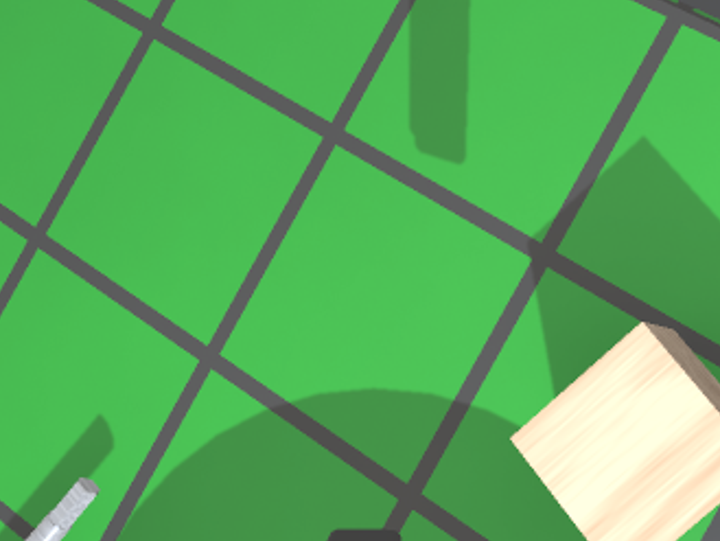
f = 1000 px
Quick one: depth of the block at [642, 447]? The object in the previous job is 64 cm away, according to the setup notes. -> 16.1 cm
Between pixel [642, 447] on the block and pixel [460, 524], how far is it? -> 5.6 cm
